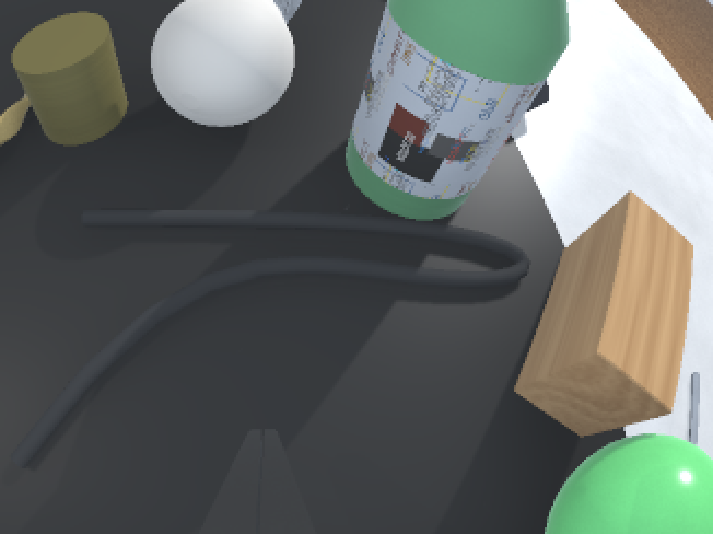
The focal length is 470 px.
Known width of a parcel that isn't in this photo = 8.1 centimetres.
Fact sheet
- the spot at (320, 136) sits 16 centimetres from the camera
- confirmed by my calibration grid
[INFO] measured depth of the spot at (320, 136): 16 centimetres
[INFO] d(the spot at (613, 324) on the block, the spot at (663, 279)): 3 centimetres
